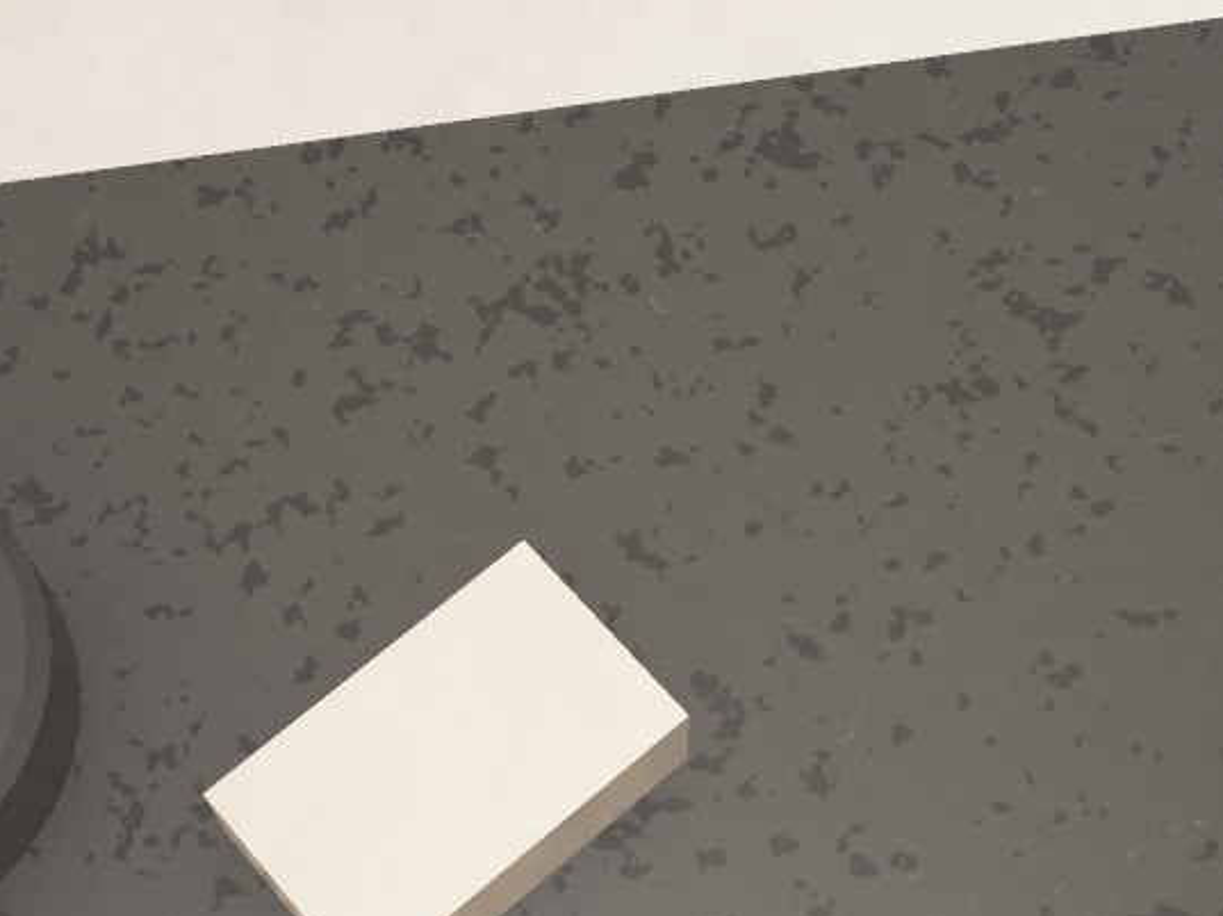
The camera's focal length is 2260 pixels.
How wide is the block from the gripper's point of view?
57 mm
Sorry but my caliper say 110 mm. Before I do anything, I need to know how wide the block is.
110 mm
